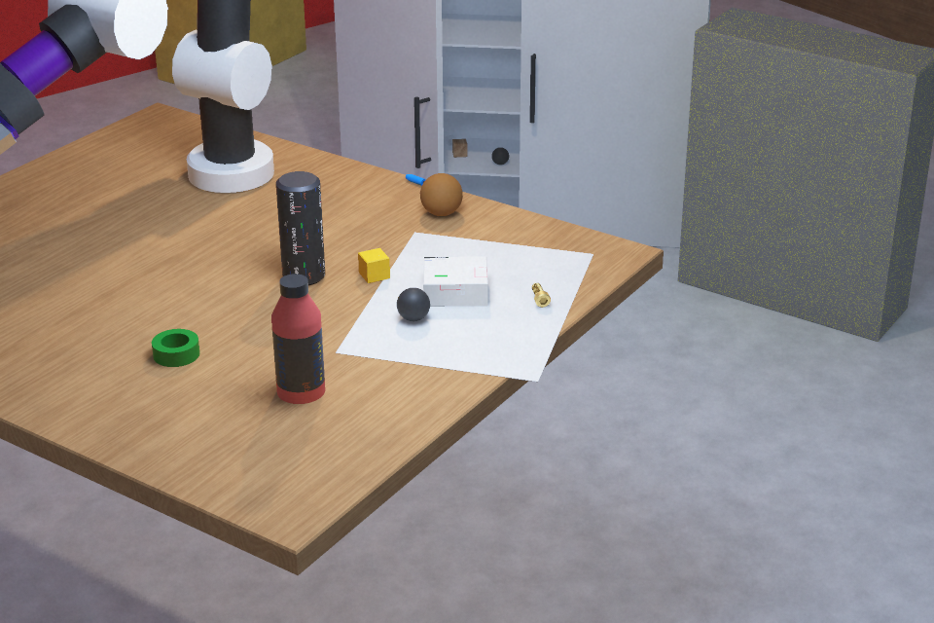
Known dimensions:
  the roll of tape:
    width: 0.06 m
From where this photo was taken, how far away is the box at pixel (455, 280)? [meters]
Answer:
2.19 m
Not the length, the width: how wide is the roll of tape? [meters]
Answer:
0.06 m
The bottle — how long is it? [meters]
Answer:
0.17 m
